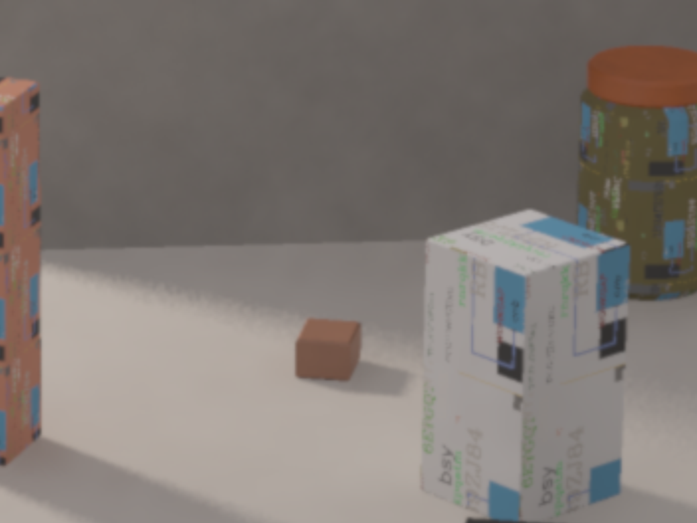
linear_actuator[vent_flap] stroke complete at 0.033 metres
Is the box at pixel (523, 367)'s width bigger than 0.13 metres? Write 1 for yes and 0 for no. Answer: 0
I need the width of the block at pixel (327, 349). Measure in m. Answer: approx. 0.03 metres
